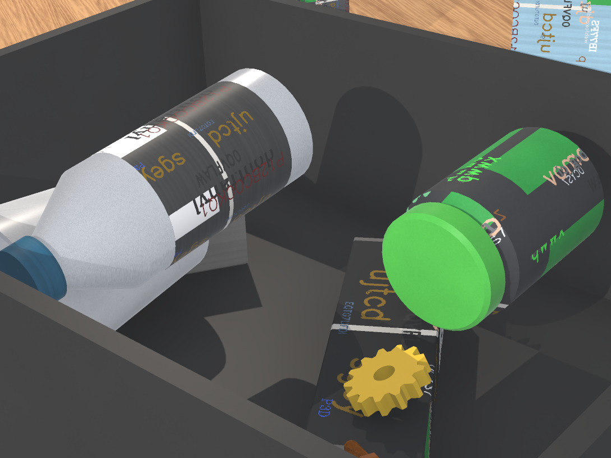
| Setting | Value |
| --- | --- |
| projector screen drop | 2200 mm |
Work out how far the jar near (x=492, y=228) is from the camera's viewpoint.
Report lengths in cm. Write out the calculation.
True span ≈ 10.8 cm
Opposite edges: (403, 302), (580, 149)
Span in pixels = √((580 - 403)² + (302 - 149)²) = 234 px
Focal length ≈ 1150 px
Distance = focal length · true span / span in pixels = 1150 · 10.8 / 234 = 53.1 cm
